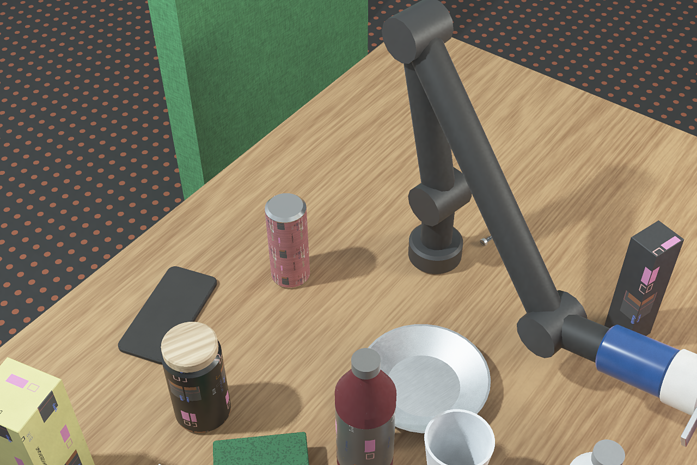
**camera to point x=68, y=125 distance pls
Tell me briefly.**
It's about 2959 millimeters away.

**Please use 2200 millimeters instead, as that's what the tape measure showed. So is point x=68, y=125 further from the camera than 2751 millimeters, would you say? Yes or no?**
no

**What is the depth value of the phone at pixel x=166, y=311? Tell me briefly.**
That's 919 millimeters.

